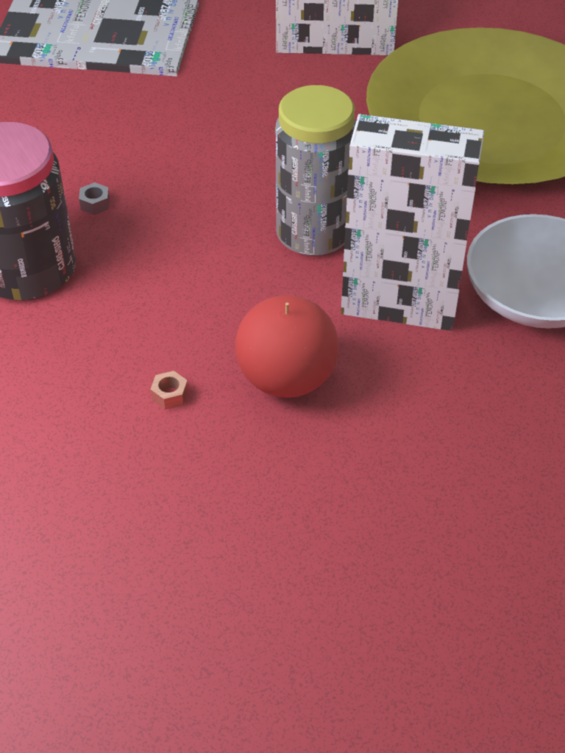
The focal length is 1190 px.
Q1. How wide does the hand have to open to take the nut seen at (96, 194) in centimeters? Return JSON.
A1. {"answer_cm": 2.7}

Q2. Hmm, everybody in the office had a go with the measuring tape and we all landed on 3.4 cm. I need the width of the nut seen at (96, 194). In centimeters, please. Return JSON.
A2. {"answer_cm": 3.4}

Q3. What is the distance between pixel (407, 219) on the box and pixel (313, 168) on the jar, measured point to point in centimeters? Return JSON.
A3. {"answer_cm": 13.1}

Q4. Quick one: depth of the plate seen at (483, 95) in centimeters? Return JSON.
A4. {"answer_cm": 148.7}

